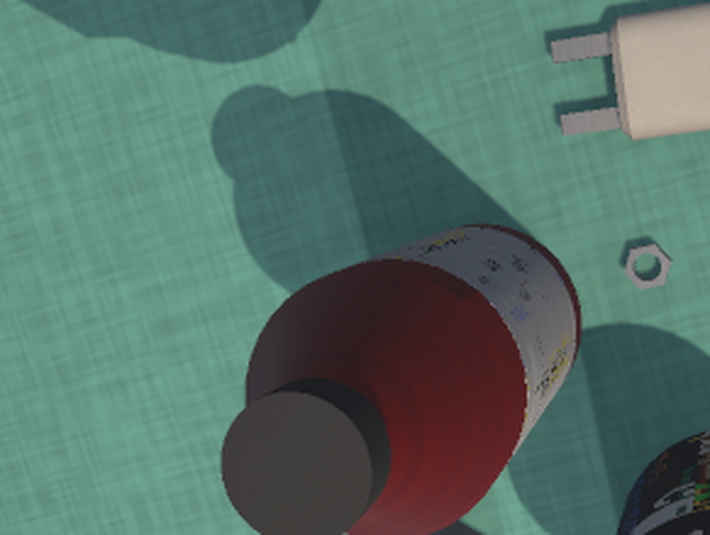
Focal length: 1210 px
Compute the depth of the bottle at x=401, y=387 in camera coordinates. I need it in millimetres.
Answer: Approx. 248 mm
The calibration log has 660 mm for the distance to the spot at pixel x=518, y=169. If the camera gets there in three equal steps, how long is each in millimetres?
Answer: 220 mm
